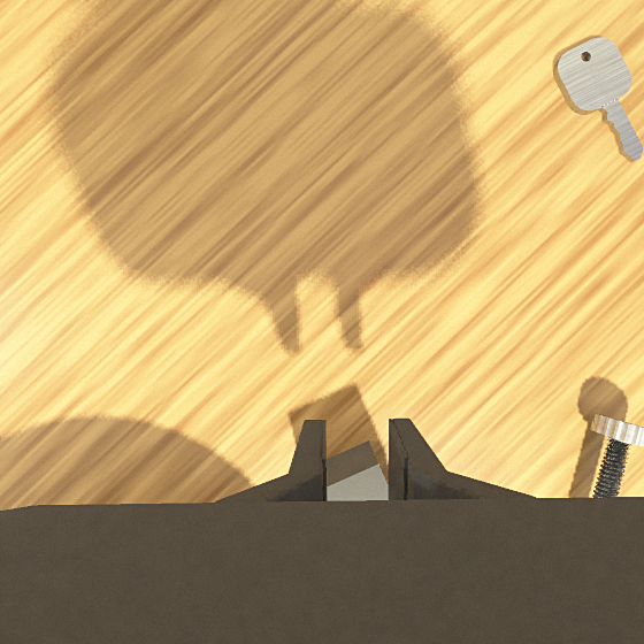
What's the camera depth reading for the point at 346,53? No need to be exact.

17 centimetres.

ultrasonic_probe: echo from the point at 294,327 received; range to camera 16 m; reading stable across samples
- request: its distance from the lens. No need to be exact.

16 m can't be right. It looks like about 16 centimetres.

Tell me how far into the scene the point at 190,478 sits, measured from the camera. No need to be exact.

16 centimetres.

